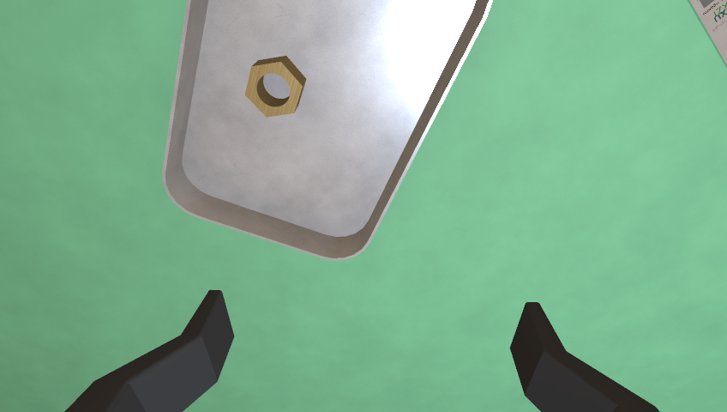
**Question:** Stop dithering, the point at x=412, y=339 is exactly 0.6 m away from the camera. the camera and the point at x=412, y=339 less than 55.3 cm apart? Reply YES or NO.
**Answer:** NO

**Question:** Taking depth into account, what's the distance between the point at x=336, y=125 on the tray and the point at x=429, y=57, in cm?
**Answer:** 11.5 cm

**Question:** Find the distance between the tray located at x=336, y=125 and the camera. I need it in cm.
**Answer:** 41.9 cm

